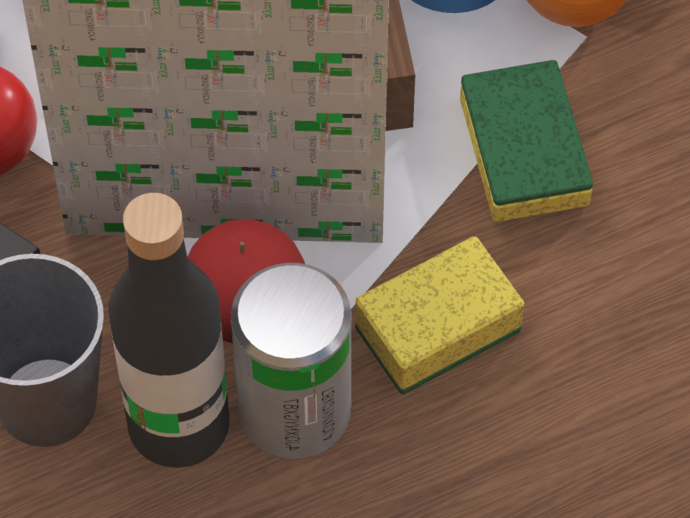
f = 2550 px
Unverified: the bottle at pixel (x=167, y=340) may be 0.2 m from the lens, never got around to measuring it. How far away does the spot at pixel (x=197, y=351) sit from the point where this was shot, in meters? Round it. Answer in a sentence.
The depth is 1.4 m.
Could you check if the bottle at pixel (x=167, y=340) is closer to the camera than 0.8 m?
No
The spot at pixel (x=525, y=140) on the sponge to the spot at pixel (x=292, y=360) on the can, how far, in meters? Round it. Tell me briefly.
About 0.3 m.
